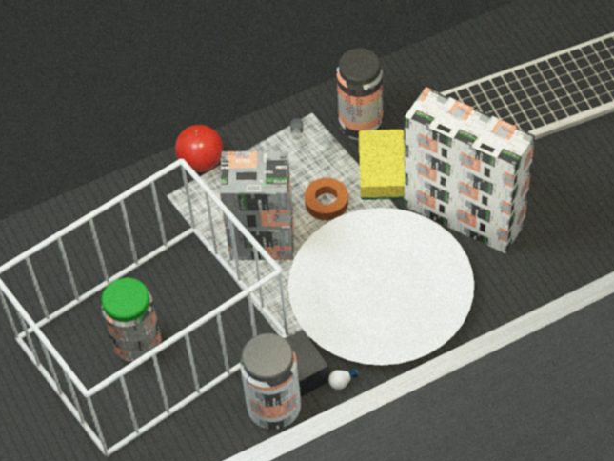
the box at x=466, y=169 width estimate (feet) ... 0.6
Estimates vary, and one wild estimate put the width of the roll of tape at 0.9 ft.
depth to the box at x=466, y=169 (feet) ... 7.2
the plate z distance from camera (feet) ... 7.5
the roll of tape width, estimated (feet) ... 0.2
